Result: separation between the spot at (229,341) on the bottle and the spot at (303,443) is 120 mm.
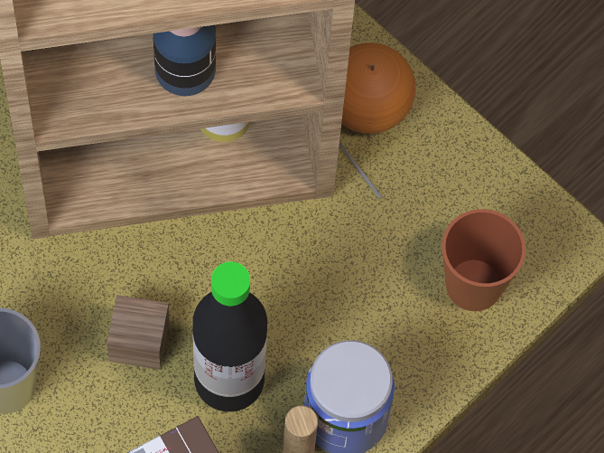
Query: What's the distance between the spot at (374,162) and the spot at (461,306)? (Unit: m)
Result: 0.16
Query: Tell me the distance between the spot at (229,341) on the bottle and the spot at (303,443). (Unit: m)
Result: 0.12
